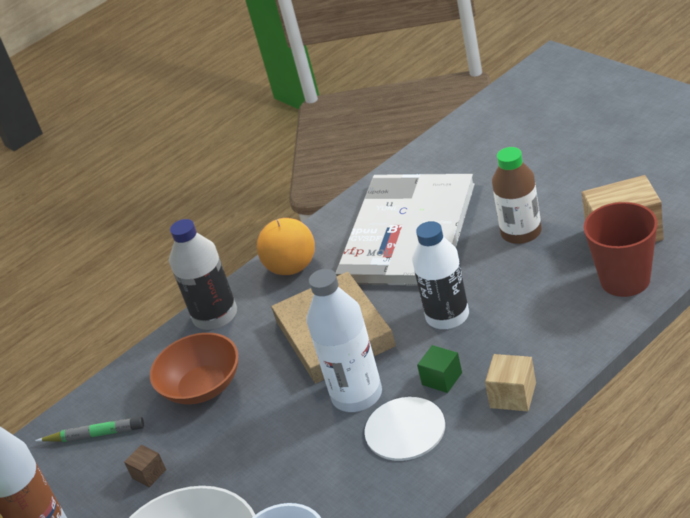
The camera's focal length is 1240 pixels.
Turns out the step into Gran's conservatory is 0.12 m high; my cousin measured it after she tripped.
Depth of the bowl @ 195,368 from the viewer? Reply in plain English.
It's about 1.52 m away.

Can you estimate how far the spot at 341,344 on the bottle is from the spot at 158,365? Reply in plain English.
Roughly 0.27 m in a straight line.

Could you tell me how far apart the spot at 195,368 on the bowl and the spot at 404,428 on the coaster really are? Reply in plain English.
0.3 m or so.

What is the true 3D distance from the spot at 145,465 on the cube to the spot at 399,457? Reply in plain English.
Just about 0.29 m.

